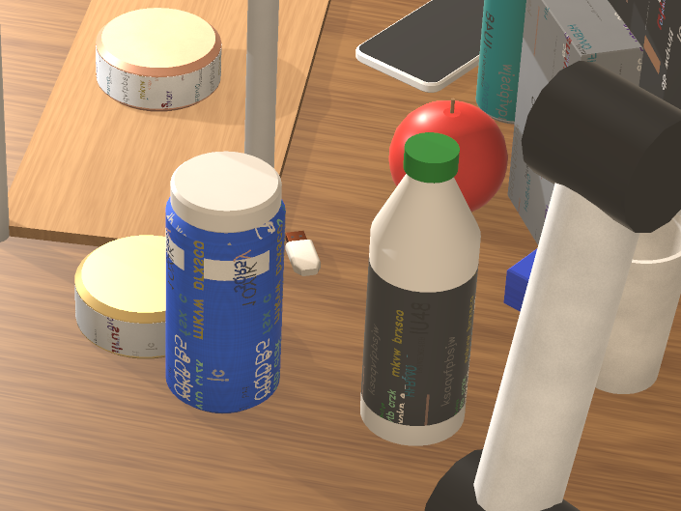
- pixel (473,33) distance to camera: 1.8 metres
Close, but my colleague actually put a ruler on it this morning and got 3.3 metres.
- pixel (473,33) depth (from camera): 3.3 metres
